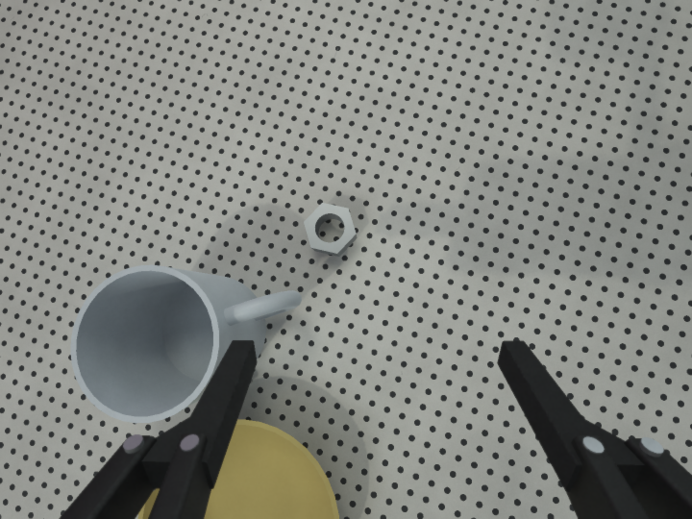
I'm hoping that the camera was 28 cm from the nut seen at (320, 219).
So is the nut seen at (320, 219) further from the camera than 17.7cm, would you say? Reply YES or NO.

YES

